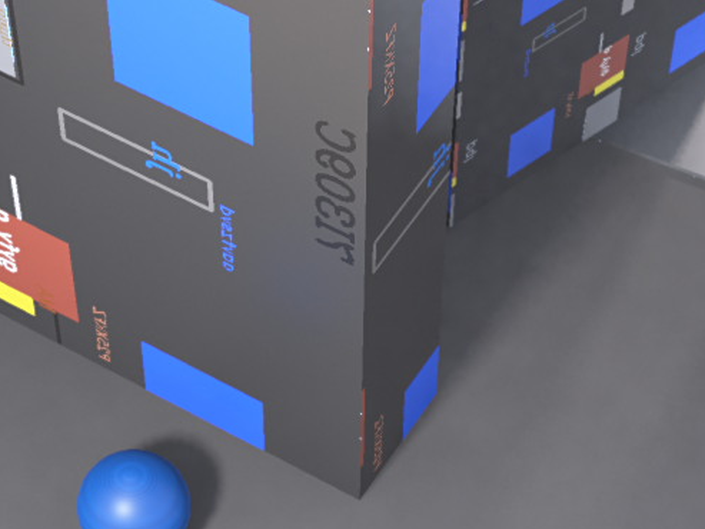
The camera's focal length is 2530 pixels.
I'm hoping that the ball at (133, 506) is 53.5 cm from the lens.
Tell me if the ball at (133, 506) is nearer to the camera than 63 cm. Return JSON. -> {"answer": false}
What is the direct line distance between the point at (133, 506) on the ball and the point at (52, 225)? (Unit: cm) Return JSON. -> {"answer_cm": 10.4}
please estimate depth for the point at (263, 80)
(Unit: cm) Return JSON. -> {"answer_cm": 75.6}
